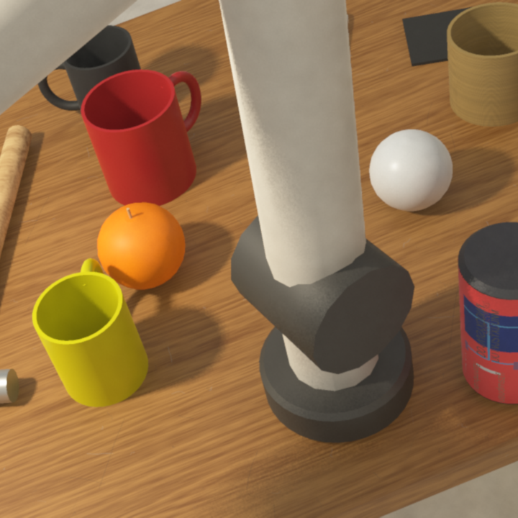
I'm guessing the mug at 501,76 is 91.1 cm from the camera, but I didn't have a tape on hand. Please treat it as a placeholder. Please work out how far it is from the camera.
~87.5 cm
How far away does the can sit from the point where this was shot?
~64.8 cm
